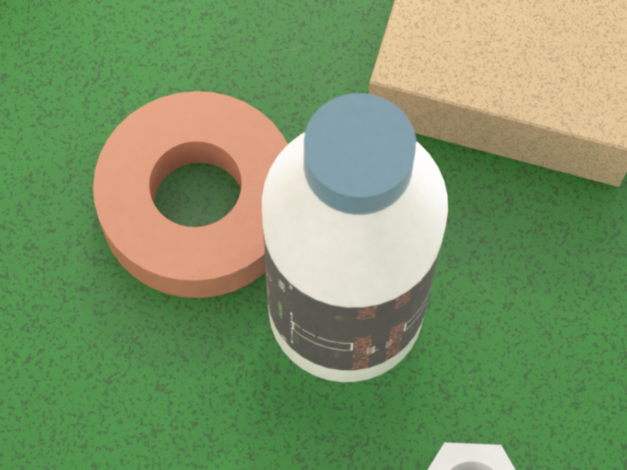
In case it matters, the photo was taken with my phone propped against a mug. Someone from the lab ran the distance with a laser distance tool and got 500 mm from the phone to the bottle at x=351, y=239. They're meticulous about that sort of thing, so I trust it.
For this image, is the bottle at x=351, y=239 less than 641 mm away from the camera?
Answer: Yes.
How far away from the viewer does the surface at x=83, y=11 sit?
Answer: Around 678 mm.
